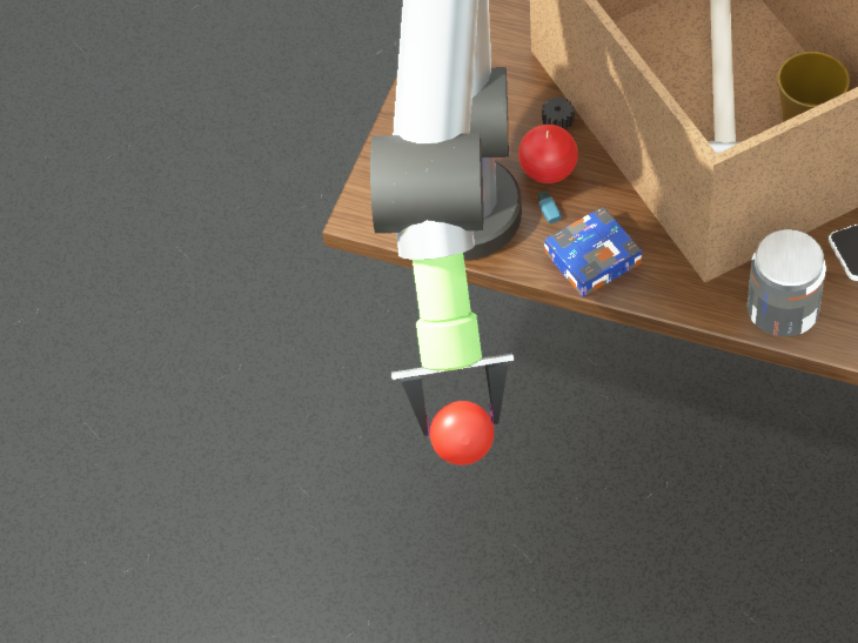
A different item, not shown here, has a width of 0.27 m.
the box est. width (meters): 0.09
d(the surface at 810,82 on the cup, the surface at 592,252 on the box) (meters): 0.35
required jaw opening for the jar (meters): 0.08
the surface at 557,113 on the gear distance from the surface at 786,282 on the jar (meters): 0.4
